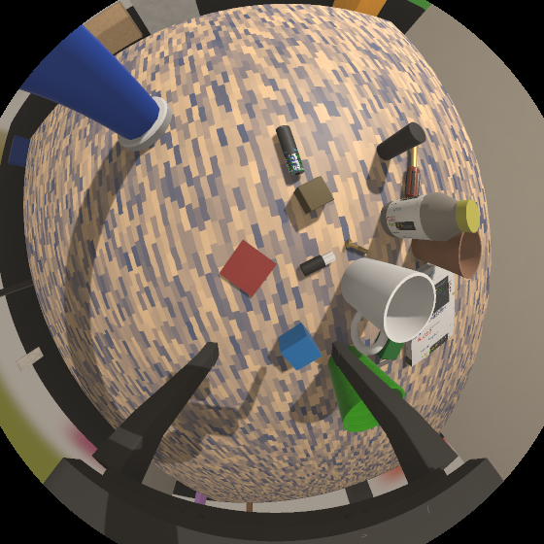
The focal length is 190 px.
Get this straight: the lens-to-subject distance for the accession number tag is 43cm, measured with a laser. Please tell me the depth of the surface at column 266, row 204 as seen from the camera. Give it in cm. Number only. 22.3
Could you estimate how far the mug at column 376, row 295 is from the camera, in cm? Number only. 16
